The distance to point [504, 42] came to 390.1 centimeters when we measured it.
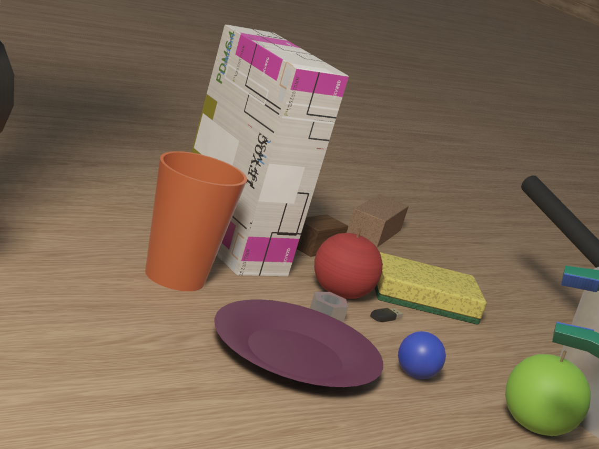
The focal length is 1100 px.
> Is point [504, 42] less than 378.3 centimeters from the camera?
No
